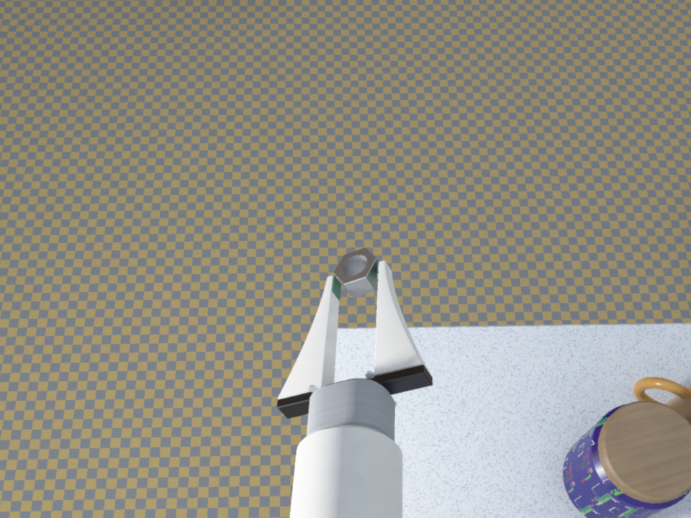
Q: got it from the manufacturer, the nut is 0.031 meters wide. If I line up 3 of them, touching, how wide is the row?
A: 0.093 meters
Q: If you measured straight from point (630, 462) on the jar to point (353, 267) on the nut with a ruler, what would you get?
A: roughly 0.352 meters
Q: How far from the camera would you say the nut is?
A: roughly 0.659 meters
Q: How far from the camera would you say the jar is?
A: roughly 0.803 meters
